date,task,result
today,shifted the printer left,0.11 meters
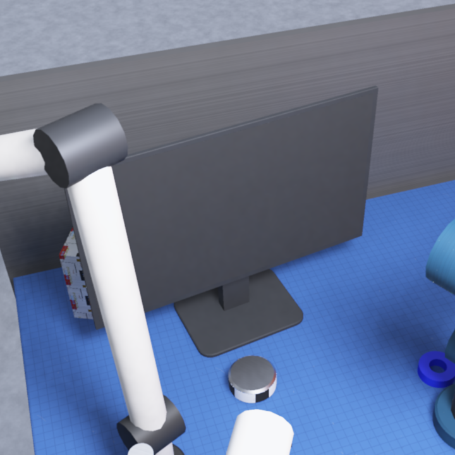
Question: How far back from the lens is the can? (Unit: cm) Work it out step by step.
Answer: Real size ≈ 8.2 cm
Edge pixels: (229, 379), (275, 379)
Apparent size = 275 − 229 = 46 px
Focal length ≈ 760 px
Distance = focal length × real size ÷ apparent size = 760 × 8.2 ÷ 46 = 135.5 cm
